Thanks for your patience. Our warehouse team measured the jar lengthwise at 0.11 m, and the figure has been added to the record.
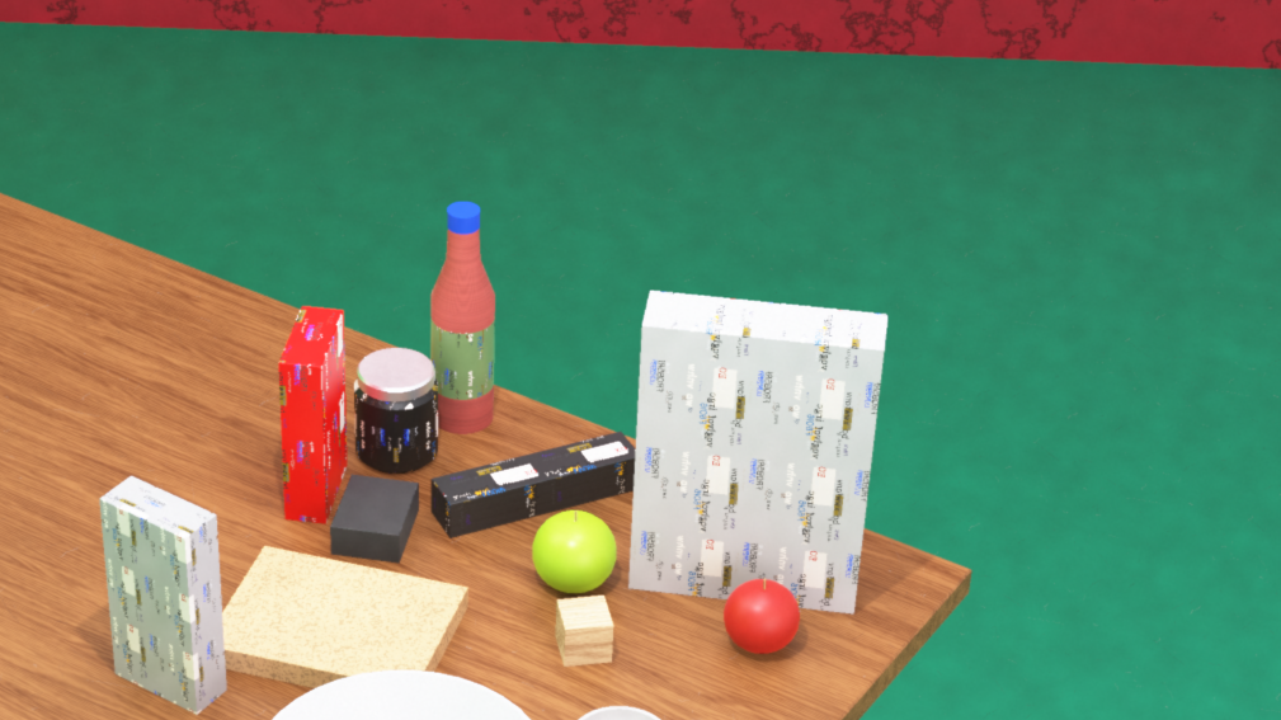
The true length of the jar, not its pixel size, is 0.11 m.
